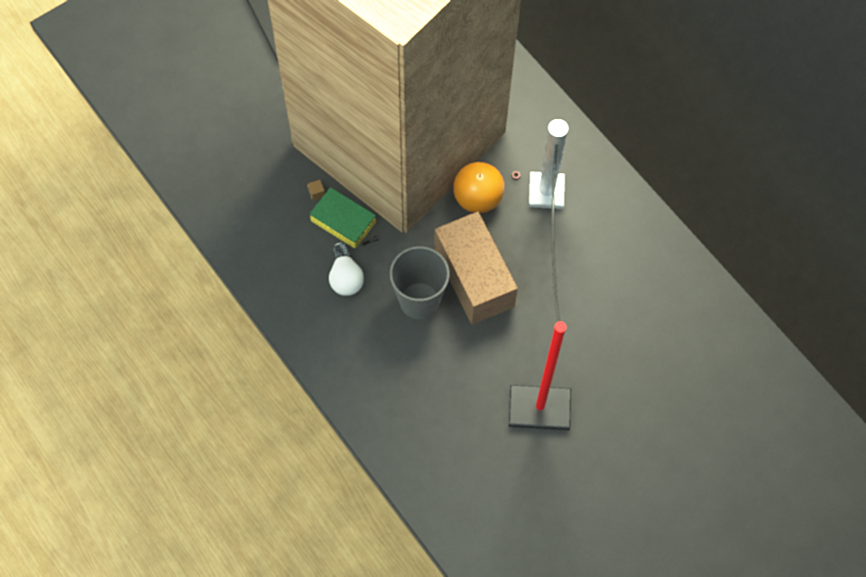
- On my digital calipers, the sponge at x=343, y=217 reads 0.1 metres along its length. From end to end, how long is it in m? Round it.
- 0.1 metres
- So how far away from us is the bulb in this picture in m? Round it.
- 2.3 metres
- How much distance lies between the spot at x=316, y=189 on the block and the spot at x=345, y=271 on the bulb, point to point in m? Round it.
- 0.2 metres
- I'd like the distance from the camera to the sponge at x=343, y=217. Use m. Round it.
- 2.3 metres
